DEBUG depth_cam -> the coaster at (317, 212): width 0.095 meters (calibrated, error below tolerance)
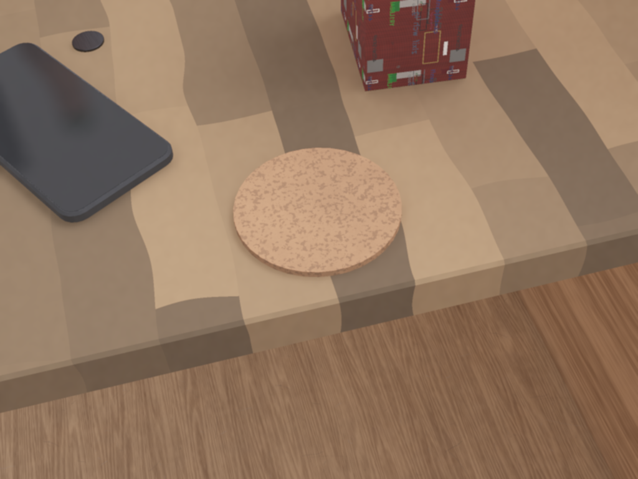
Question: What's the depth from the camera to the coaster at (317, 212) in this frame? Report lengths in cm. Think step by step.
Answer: Real size ≈ 9.5 cm (given)
Opposite edges: (233, 212), (400, 212)
Size in the image = 400 - 233 = 167 px
Focal length ≈ 860 px
Depth = focal length * real size / size in the image = 860 * 9.5 / 167 = 48.9 cm
